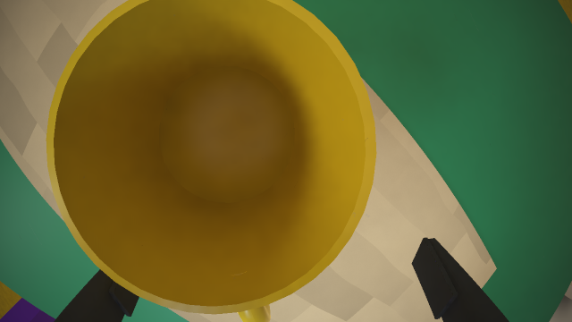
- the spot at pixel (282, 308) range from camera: 17.2 cm
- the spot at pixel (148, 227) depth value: 8.5 cm
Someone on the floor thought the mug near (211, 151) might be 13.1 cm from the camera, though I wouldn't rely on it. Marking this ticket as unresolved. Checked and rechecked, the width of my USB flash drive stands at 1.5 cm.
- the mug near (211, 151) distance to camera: 14.3 cm
